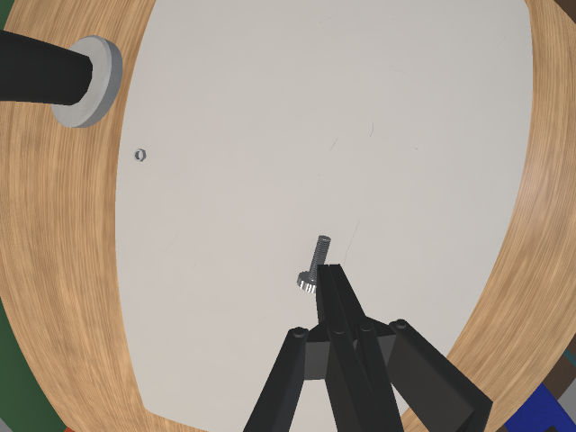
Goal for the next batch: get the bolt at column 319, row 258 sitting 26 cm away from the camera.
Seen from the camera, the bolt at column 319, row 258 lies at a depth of 18.9 cm.
